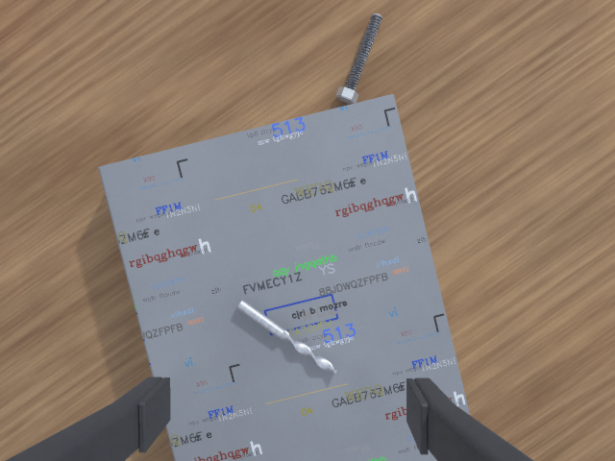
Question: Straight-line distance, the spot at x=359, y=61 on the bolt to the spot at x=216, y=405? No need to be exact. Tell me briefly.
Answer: Roughly 18cm.

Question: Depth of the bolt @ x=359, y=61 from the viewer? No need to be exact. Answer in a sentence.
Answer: The camera is 25cm from the bolt @ x=359, y=61.

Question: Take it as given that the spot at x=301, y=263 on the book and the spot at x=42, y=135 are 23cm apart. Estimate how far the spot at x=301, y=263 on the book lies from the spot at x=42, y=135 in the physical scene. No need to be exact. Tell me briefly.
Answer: Based on your figure, 23cm.

